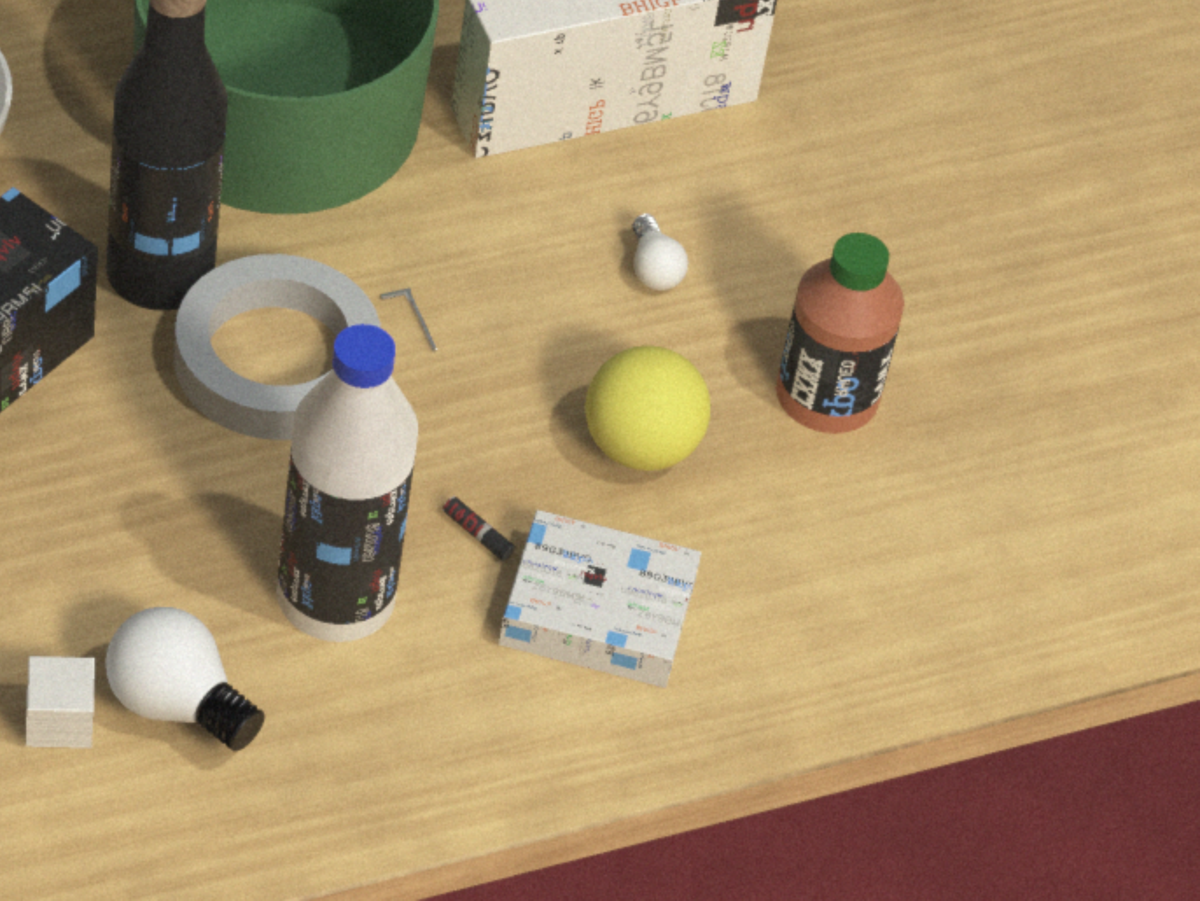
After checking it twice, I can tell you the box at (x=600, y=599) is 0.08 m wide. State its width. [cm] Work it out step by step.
True size = 8.0 cm (as stated)
Answer: 8.0 cm
